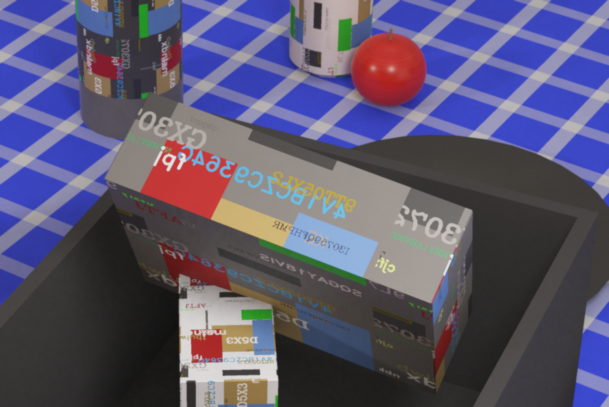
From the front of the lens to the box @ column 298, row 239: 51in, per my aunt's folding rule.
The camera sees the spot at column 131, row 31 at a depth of 72.9in.
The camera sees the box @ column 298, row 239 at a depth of 51in.
